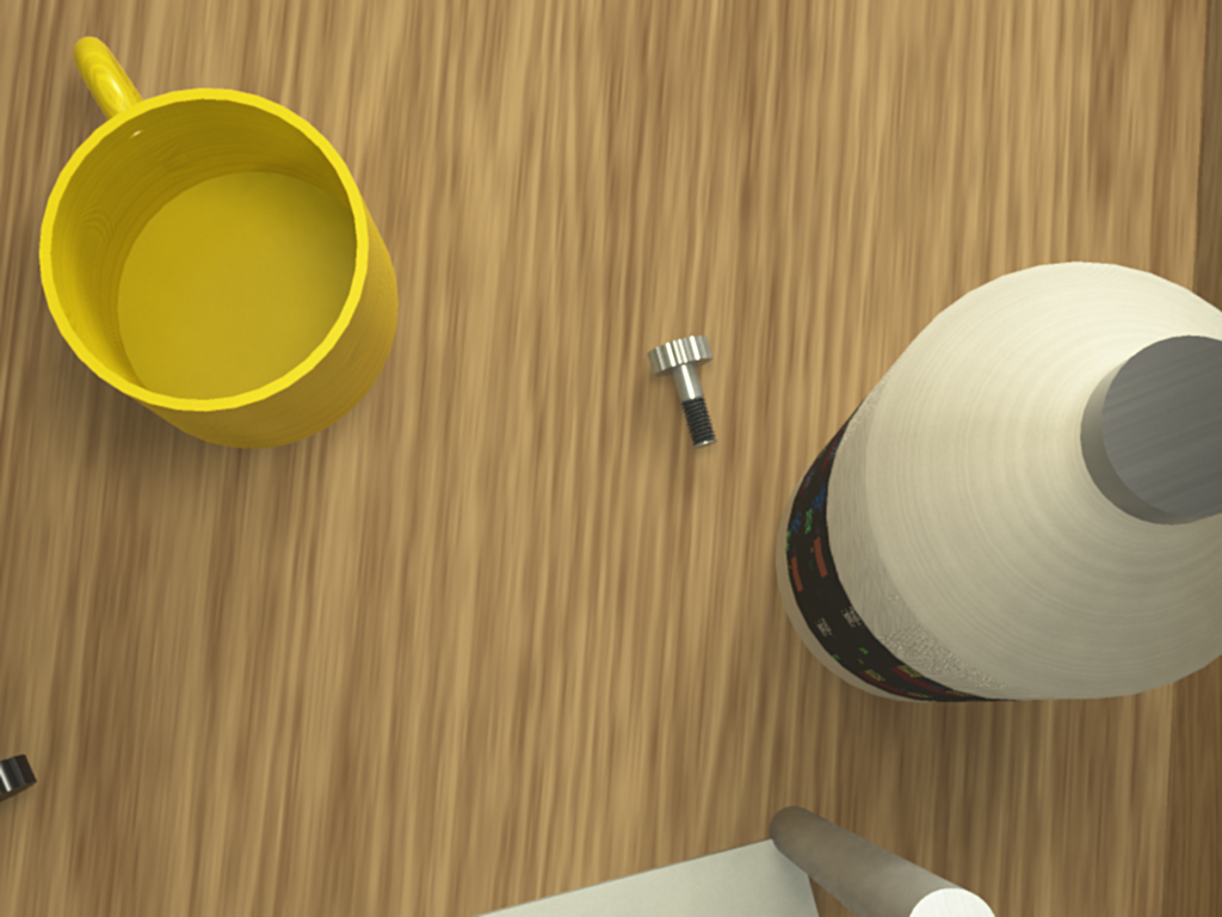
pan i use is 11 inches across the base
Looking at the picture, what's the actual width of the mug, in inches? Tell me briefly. 4.4 inches wide.
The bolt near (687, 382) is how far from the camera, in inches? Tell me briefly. It's about 25.5 inches away.
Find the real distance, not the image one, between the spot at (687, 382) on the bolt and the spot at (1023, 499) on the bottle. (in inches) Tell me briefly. About 10.7 inches, straight-line.
